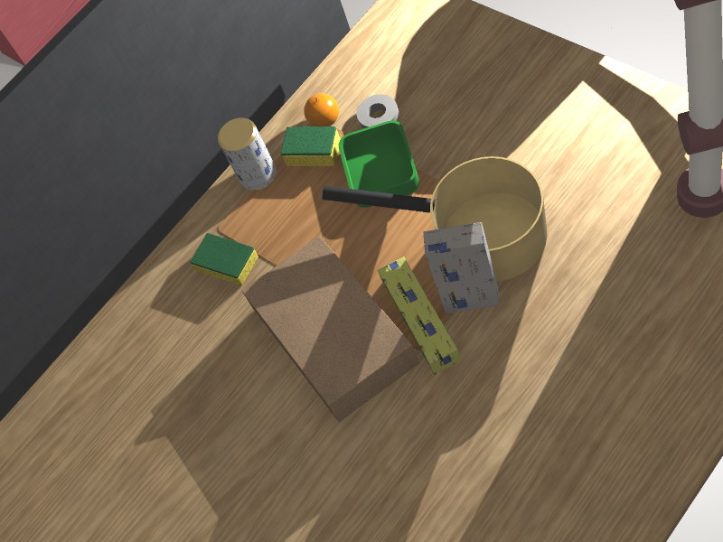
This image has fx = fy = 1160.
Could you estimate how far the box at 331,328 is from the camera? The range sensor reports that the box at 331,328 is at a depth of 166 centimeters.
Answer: In camera coordinates, the box at 331,328 has a depth of 166 centimeters.
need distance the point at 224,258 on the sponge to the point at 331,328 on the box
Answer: Taking depth into account, the point at 224,258 on the sponge and the point at 331,328 on the box are 25 centimeters apart.
